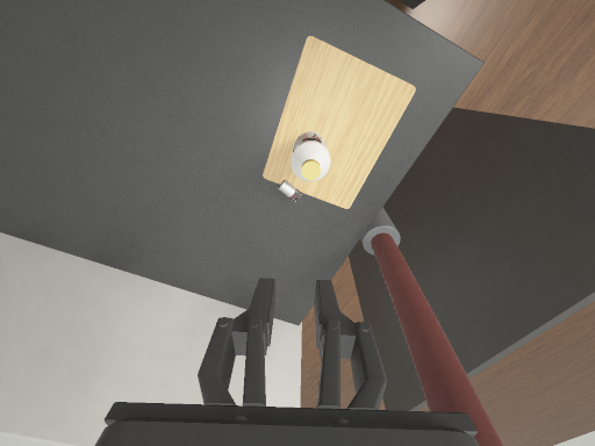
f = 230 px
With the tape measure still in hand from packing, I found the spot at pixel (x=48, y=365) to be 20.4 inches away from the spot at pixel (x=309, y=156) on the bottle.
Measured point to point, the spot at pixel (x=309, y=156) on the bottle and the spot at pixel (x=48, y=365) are 20.4 inches apart.
